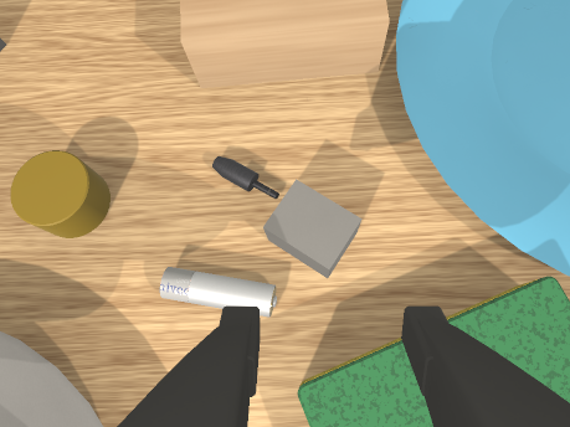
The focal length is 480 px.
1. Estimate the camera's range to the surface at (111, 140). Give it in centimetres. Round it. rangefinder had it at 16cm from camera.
16
